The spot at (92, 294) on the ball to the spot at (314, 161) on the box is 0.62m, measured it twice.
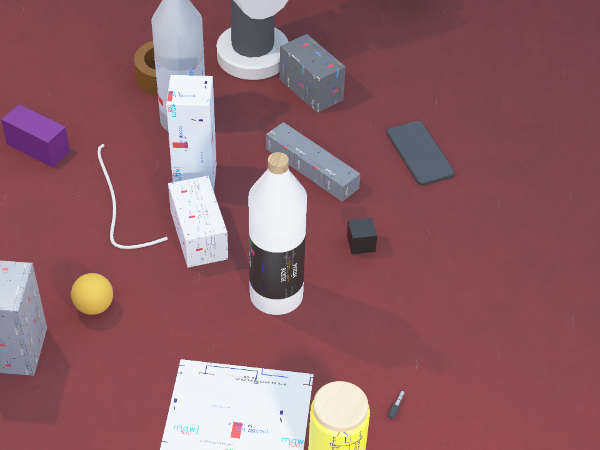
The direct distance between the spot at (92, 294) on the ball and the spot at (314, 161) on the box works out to 0.62m.
